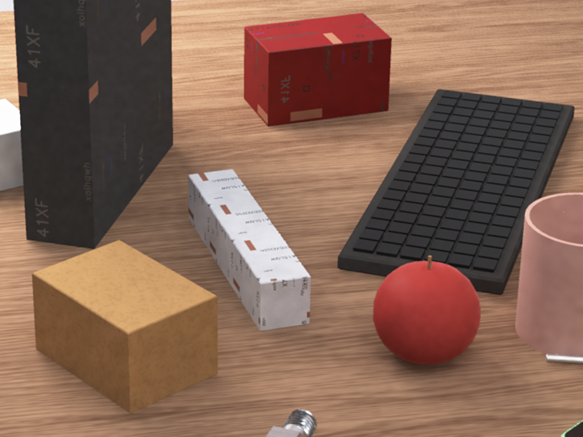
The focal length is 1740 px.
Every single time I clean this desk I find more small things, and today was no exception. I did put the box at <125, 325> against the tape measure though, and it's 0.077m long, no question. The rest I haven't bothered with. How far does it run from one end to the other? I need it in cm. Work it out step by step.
Actual size = 7.7 cm (from the question)
Answer: 7.7 cm
